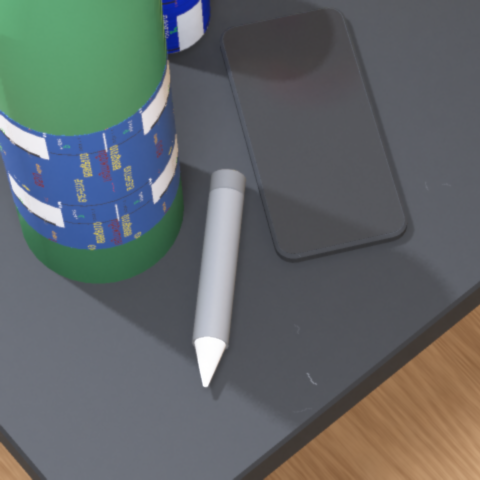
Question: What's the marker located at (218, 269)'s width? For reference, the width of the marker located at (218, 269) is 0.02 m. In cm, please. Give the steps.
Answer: Physical span ≈ 2.0 cm (your figure)
Answer: 2.0 cm
